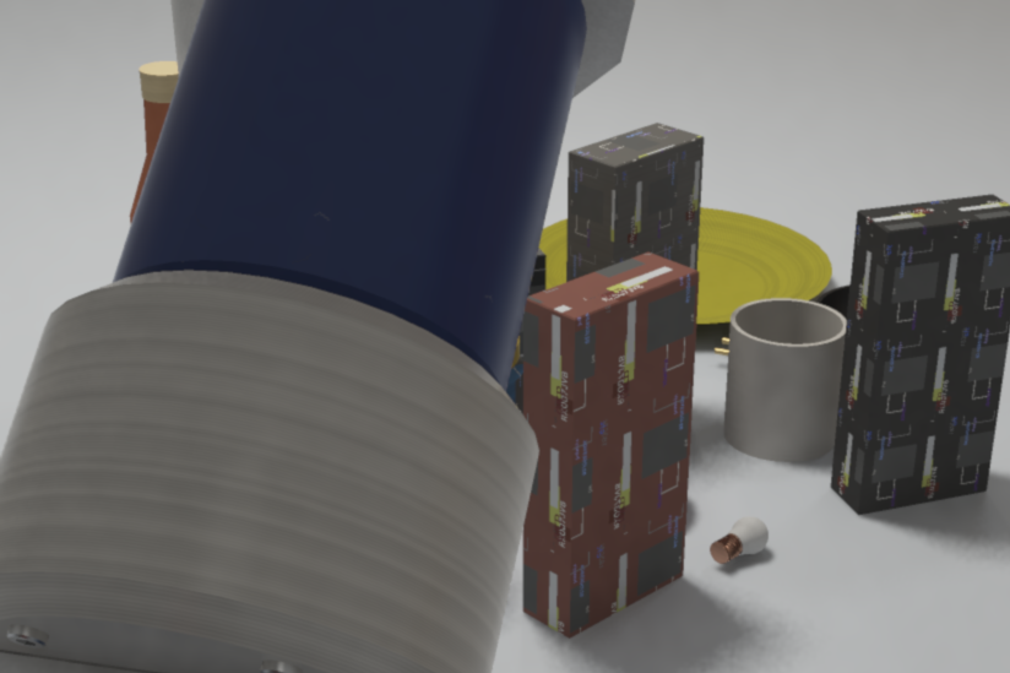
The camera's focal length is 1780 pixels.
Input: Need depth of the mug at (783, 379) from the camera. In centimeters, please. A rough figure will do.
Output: 112 cm.
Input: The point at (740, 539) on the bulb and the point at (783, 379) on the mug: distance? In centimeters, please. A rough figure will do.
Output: 14 cm.
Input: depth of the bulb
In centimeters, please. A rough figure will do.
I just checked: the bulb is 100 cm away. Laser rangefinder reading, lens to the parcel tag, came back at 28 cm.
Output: 100 cm.
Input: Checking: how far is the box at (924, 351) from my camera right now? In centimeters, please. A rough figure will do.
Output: 102 cm.
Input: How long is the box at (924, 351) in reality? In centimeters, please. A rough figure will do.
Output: 18 cm.
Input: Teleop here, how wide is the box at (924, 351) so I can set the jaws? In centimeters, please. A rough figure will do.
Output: 10 cm.
